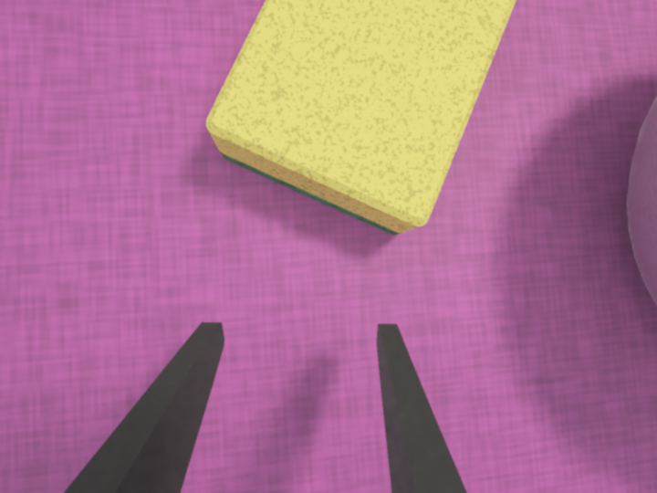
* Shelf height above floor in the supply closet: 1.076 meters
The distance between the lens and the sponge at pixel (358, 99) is 0.107 meters.
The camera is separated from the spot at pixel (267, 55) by 0.104 meters.
